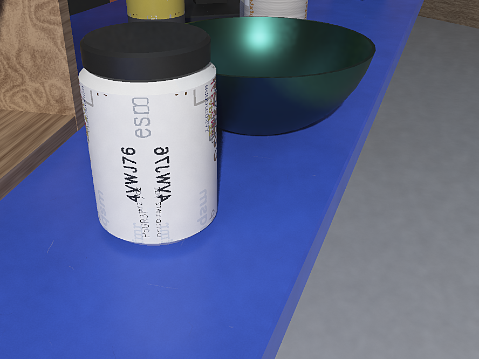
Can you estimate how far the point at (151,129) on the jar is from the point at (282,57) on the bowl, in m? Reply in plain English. I get 0.3 m.
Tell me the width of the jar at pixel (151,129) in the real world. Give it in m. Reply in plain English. I'd say 0.07 m.
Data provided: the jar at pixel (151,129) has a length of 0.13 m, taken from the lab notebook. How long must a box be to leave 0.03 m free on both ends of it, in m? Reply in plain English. Going by the figure you gave, it's 0.19 m.
